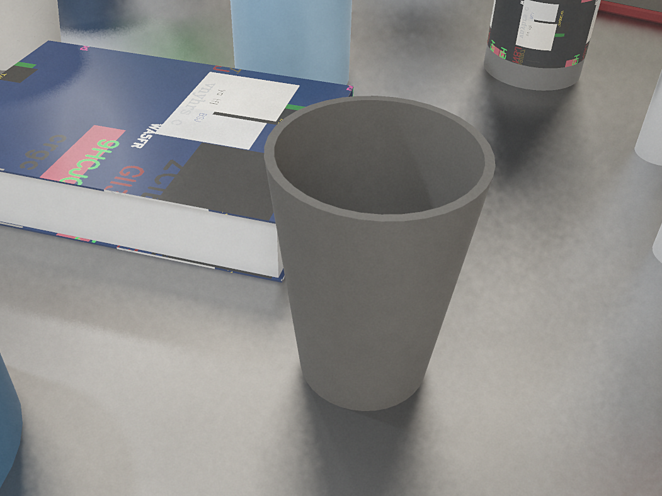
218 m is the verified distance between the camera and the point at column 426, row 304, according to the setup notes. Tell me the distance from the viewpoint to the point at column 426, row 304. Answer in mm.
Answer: I think there's been a mix-up: it looks like 218 mm, not 218 m.
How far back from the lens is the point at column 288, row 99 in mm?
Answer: 362 mm
